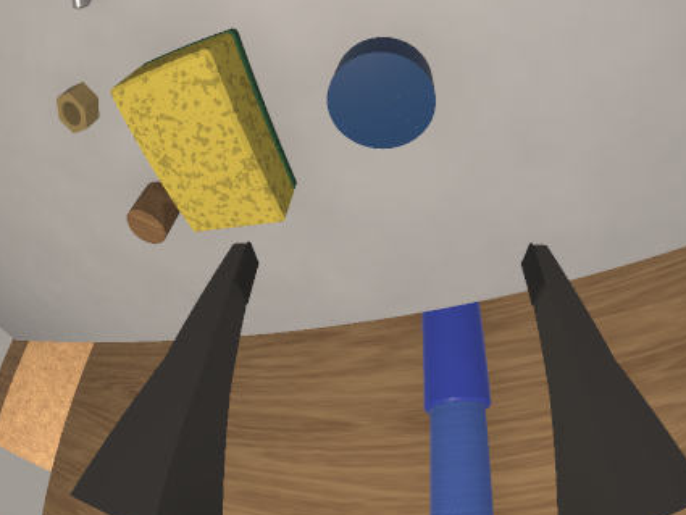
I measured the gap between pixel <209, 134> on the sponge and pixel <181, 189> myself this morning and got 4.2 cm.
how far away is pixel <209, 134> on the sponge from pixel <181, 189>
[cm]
4.2
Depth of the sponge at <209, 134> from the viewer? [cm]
15
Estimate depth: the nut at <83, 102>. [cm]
16.4
